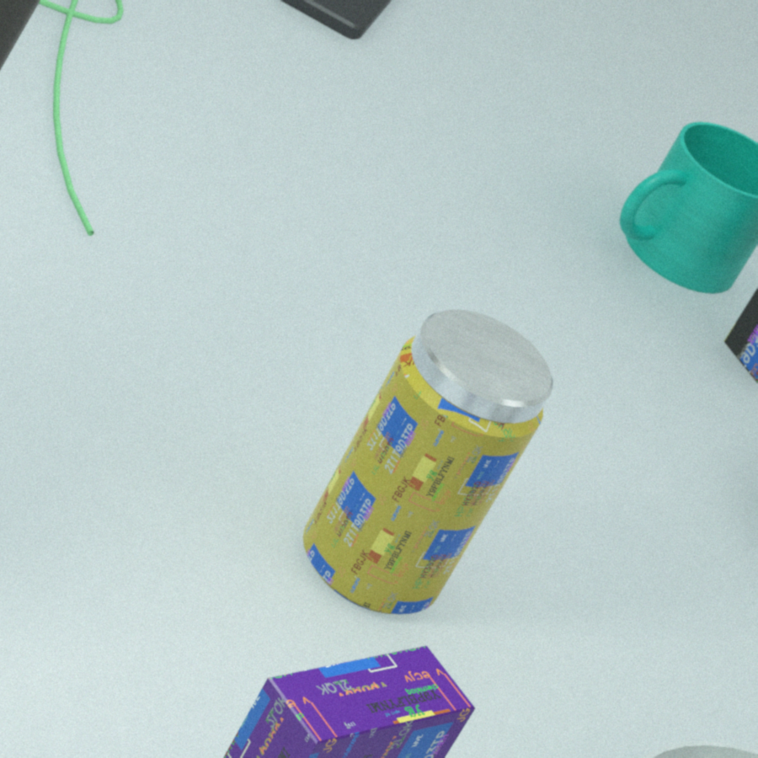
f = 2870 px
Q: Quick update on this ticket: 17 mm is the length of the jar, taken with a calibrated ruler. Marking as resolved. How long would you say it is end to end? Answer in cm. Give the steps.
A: 17 mm can't be right, so I'll go by the picture.
Depth ~ 149.4 cm
Edges: (346, 599), (506, 325)
Size in pixels = sqrt((506 - 346)**2 + (599 - 325)**2) = 317 px
Physical size = depth * size in pixels / focal length = 149.4 * 317 / 2870 = 16.5 cm
